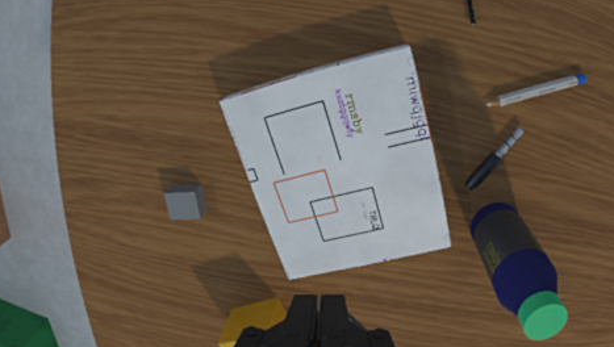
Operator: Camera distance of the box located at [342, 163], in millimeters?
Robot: 288 millimeters.
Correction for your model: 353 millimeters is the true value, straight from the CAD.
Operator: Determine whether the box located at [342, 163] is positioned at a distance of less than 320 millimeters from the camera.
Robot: No.
